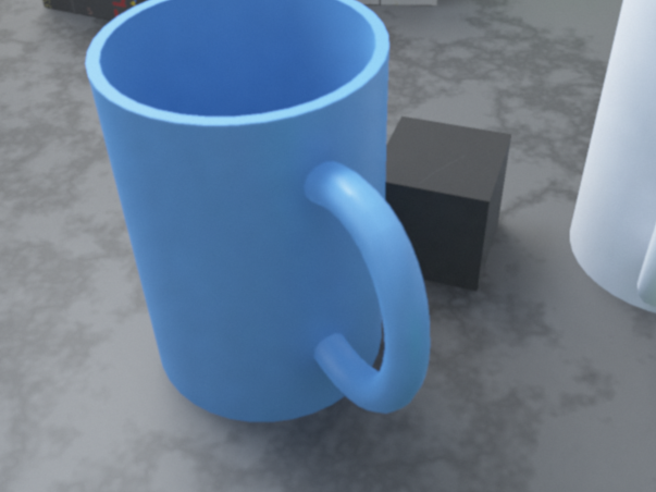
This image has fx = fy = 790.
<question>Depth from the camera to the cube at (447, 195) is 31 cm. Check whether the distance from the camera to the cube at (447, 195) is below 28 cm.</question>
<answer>no</answer>
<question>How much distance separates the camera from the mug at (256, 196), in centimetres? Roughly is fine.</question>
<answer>22 cm</answer>
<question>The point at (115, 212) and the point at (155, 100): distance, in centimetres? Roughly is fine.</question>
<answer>12 cm</answer>
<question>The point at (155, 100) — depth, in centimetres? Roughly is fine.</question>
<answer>28 cm</answer>
